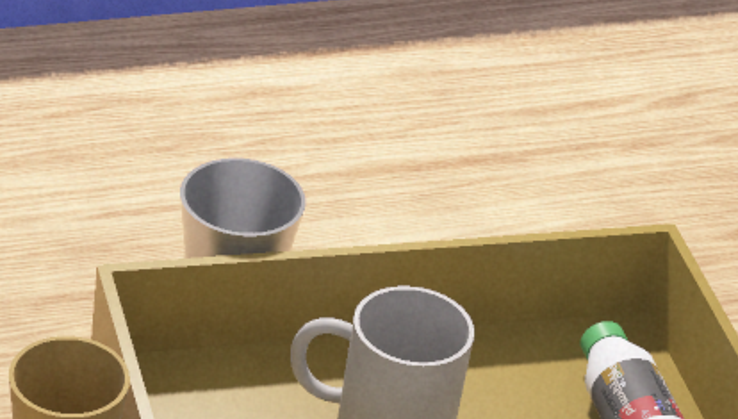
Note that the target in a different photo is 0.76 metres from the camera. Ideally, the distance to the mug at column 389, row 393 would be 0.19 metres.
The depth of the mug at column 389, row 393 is 1.54 metres.
